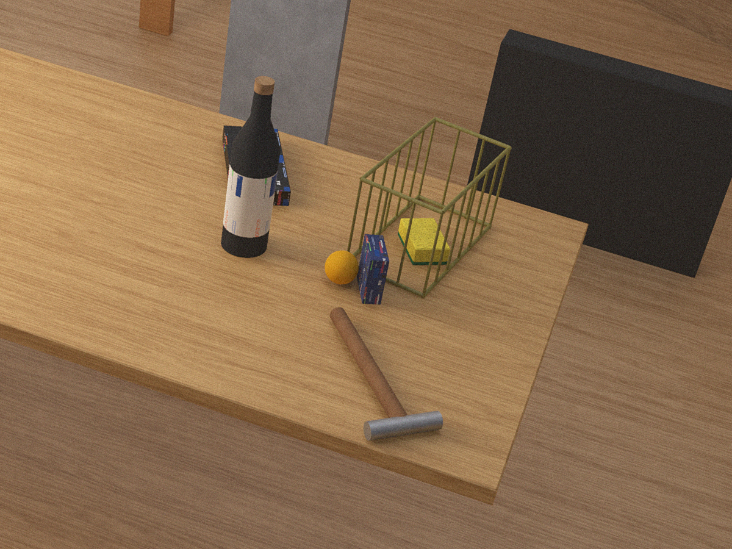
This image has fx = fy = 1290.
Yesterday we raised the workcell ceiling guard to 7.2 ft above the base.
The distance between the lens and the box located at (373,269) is 6.6 ft.
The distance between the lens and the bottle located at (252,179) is 6.6 ft.
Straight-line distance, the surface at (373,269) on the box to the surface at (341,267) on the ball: 0.2 ft.
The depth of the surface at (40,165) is 7.3 ft.
